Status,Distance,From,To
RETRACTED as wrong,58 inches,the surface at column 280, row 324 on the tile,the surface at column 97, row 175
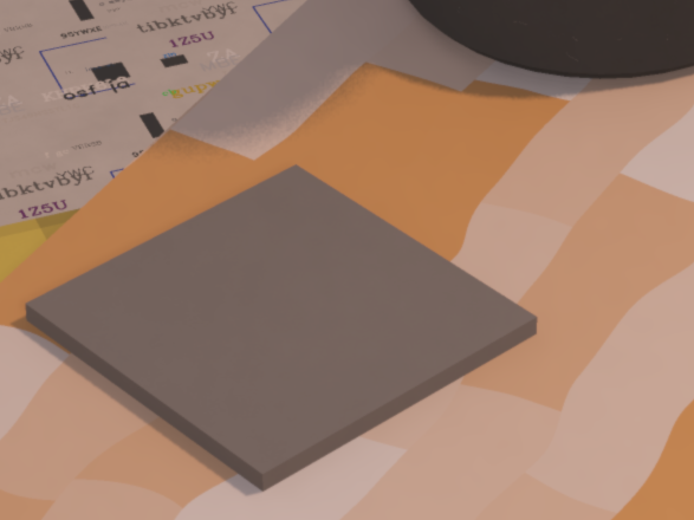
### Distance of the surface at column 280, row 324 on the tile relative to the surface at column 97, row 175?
Roughly 59.8 inches.

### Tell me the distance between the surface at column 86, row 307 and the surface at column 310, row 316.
Roughly 2 inches.

